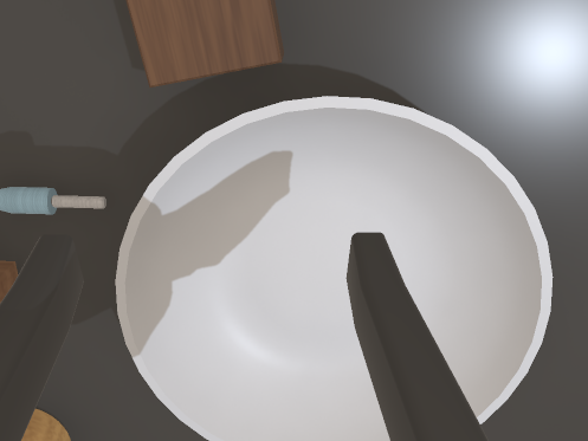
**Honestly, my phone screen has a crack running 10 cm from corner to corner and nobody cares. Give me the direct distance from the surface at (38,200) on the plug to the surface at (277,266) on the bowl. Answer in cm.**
8.2 cm

